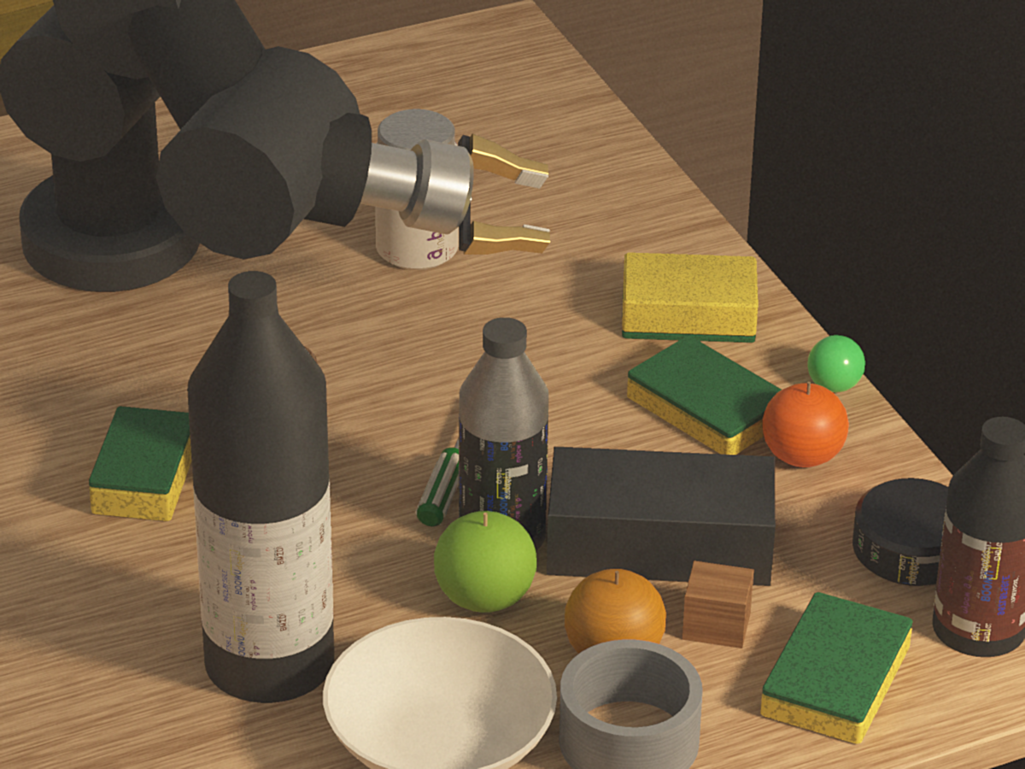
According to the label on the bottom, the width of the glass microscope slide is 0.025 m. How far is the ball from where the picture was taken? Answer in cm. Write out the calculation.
Real size ≈ 4.2 cm
Edge pixels: (810, 351), (861, 375)
Size in pixels = √((861 − 810)² + (375 − 351)²) = 56 px
Focal length ≈ 3230 px
Distance = focal length × real size / size in pixels = 3230 × 4.2 / 56 = 242.2 cm
